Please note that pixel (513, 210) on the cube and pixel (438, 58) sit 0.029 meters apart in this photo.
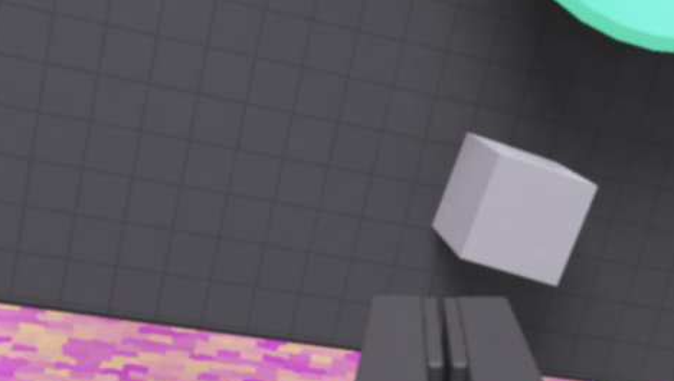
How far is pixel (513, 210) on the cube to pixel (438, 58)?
0.029 meters.
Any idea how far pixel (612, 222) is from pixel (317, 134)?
0.057 meters.
